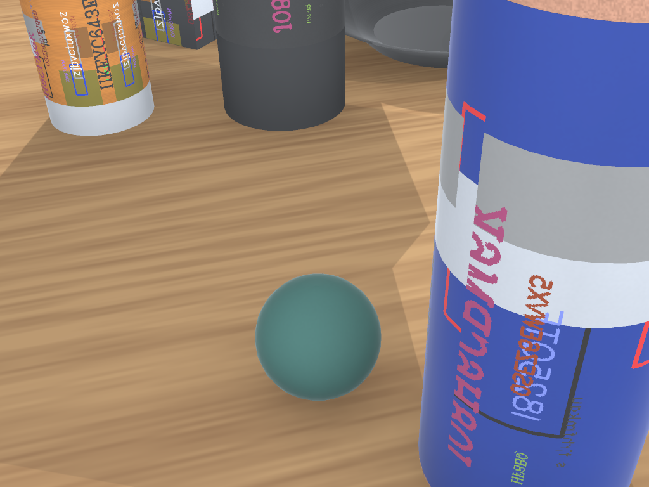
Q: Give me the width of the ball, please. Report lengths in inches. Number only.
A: 1.4
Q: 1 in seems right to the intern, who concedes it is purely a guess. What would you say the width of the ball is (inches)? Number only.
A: 1.4
